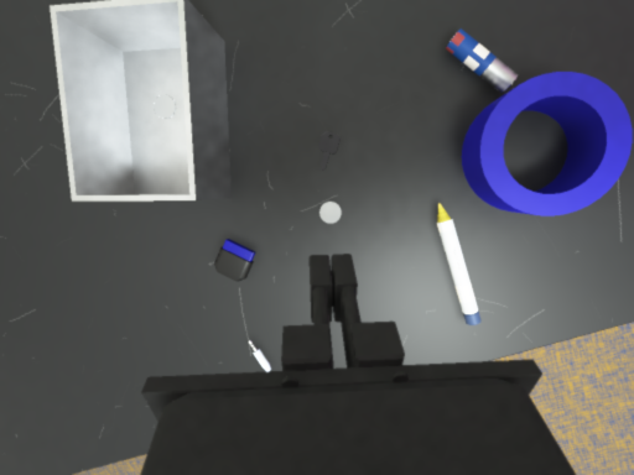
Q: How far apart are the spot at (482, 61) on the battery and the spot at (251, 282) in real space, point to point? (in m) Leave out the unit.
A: 0.303
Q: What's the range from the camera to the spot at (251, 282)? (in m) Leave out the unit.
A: 0.356
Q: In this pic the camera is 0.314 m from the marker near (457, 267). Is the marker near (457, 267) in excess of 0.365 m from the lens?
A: No
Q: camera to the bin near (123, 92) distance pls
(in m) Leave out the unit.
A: 0.336
